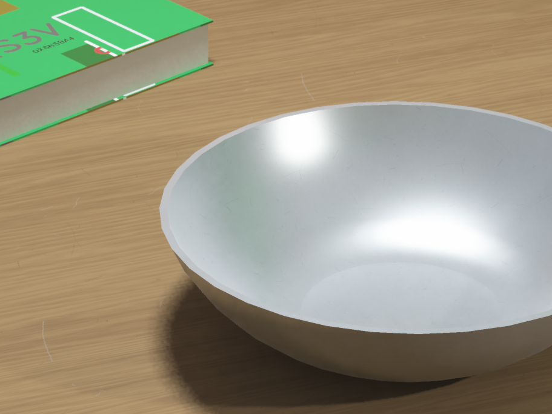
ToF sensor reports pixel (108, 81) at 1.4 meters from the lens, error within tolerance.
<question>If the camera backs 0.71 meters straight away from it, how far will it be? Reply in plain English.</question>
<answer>Going by the figure you gave, it's 2.11 meters.</answer>
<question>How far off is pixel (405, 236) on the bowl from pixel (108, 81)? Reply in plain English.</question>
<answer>I get 0.226 meters.</answer>
